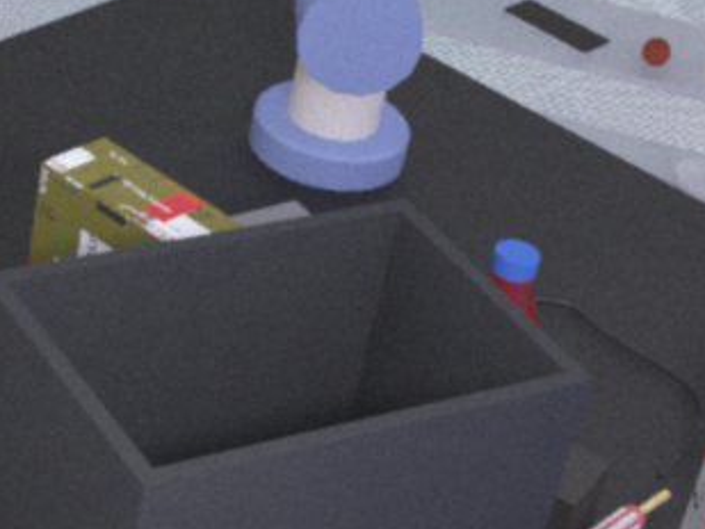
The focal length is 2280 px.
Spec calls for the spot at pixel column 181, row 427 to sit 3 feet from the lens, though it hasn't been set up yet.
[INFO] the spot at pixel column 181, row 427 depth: 5 feet
